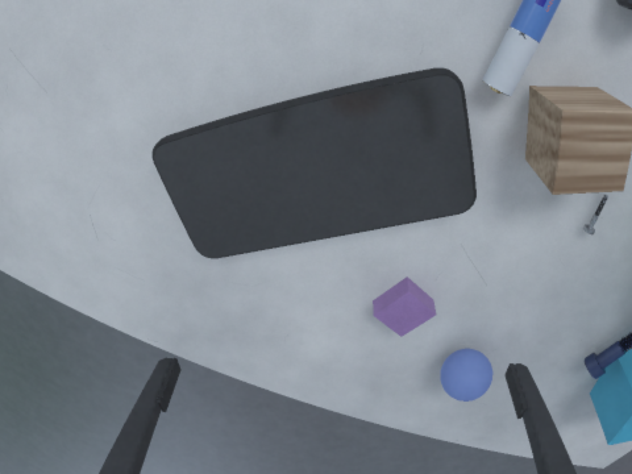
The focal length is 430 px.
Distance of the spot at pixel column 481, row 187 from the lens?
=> About 196 millimeters from the camera.
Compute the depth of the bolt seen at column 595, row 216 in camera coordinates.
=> Its depth is about 193 millimeters.
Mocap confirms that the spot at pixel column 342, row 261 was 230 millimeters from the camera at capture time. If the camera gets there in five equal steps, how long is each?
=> It works out to 46 millimeters.
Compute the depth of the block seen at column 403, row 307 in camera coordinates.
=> 228 millimeters from the camera.
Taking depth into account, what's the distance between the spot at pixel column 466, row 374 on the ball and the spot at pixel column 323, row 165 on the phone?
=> 152 millimeters
